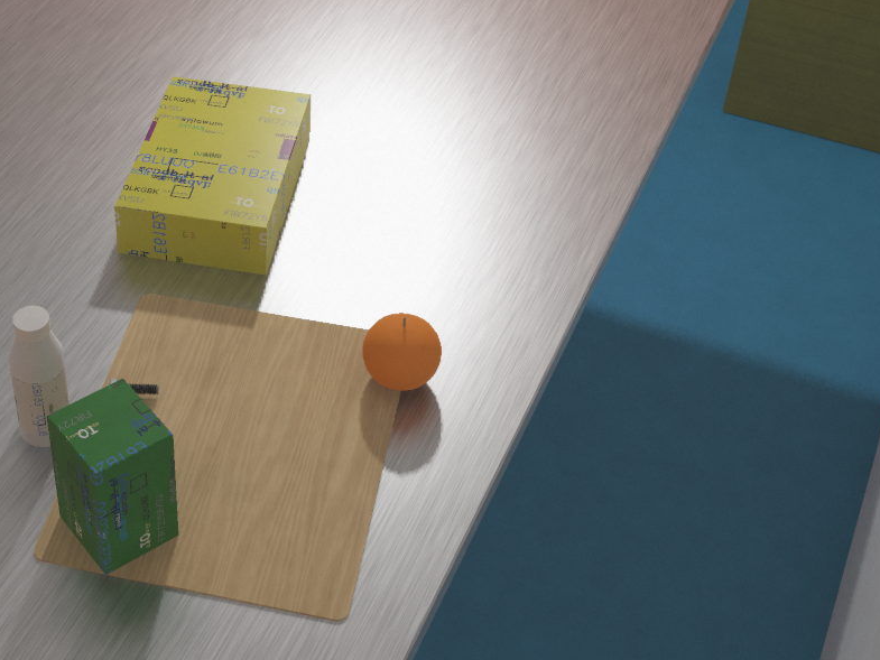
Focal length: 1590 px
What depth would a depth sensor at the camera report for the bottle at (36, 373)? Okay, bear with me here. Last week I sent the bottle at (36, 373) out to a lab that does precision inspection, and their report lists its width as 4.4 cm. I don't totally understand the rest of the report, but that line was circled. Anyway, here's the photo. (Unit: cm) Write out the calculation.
True size = 4.4 cm (your figure)
Edge pixels: (12, 380), (66, 372)
Size in the image = √((66 - 12)² + (380 - 372)²) = 55 px
Depth = focal length · true size / size in the image = 1590 · 4.4 / 55 = 127.2 cm
